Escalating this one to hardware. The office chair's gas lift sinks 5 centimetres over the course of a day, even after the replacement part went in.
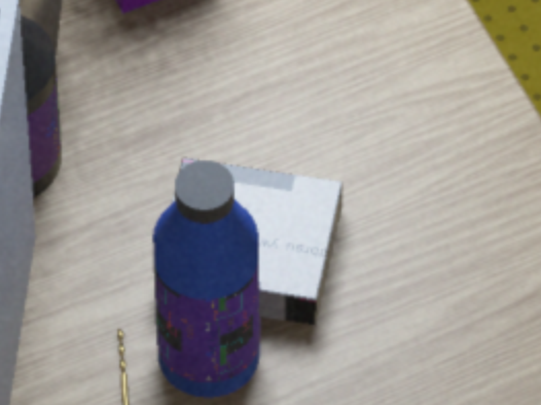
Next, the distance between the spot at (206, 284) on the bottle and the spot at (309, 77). about 24 centimetres
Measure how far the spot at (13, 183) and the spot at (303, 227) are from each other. about 18 centimetres
